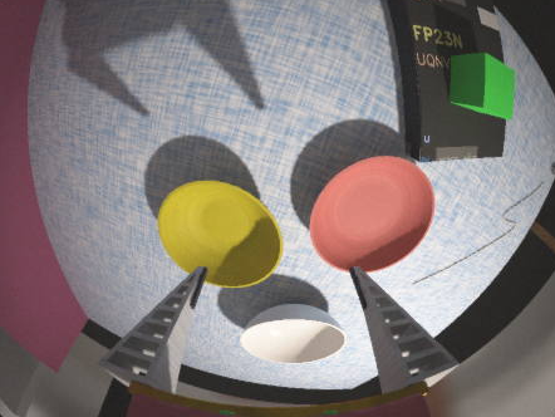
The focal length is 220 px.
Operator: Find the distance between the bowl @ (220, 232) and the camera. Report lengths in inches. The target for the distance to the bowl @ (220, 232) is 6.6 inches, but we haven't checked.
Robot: around 10.4 inches
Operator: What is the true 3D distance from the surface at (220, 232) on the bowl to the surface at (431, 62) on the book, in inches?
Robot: around 11.7 inches
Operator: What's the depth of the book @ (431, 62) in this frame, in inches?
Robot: around 5.1 inches
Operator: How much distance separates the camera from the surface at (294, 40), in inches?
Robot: around 6.3 inches
